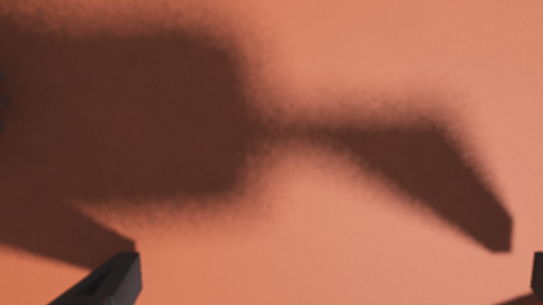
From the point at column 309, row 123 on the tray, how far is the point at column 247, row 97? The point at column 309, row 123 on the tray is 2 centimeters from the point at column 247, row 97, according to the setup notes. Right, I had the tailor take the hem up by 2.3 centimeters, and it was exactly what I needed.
No need to estimate: it's 2 centimeters.
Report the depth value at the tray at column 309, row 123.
15.7 centimeters.
